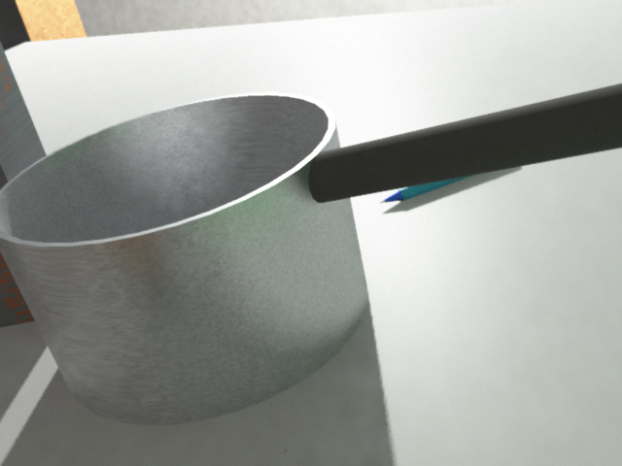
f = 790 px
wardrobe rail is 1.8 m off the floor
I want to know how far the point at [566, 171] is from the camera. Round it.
About 0.48 m.
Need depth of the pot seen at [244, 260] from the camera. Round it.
About 0.32 m.
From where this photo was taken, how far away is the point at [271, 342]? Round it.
About 0.34 m.
